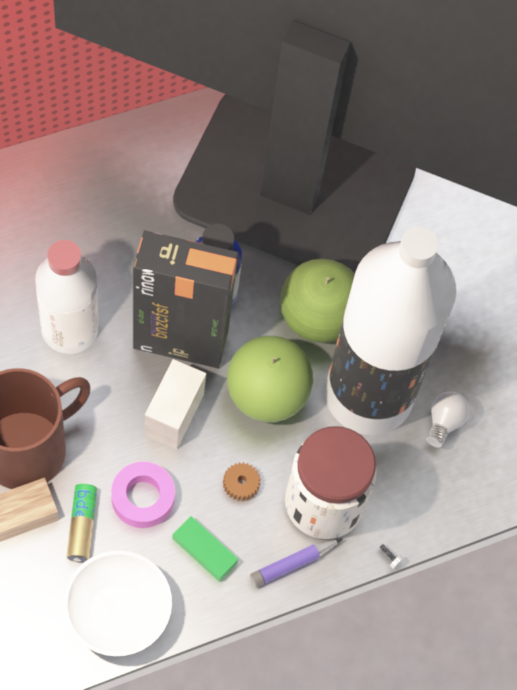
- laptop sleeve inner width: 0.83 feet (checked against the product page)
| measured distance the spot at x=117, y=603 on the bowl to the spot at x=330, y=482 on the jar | 0.8 feet |
